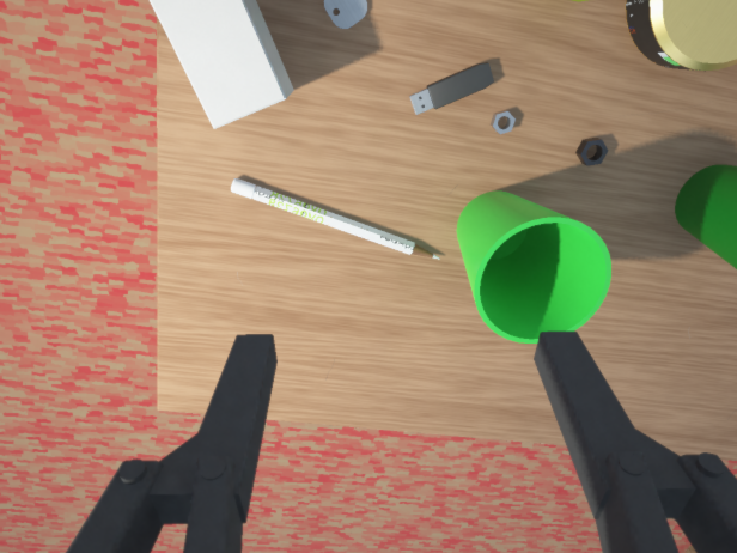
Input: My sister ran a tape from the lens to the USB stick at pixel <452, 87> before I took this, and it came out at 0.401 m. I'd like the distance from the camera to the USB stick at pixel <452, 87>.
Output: 0.401 m
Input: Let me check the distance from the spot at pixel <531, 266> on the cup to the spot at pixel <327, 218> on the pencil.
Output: 0.178 m
